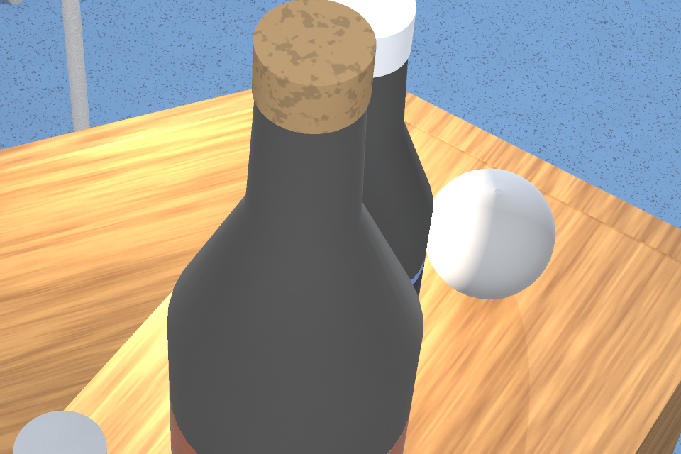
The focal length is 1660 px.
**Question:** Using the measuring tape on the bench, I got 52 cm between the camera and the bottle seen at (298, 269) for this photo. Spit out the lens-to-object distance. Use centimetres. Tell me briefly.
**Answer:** 52 cm, as you mentioned.

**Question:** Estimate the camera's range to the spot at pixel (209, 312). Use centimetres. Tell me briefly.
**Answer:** Depth: 54 cm.

